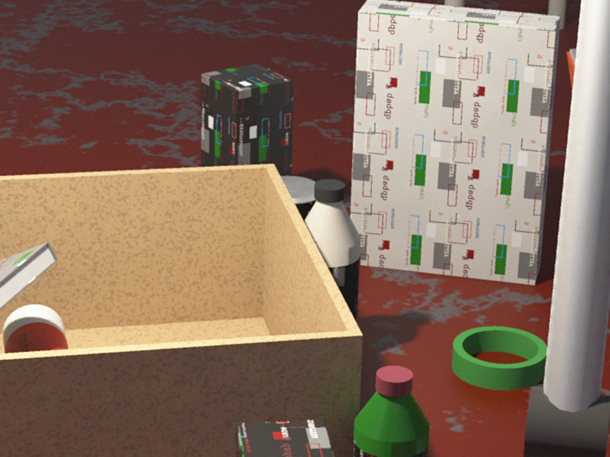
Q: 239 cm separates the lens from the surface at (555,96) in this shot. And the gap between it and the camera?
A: 239 cm from the camera.
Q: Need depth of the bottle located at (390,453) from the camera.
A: The depth is 136 cm.
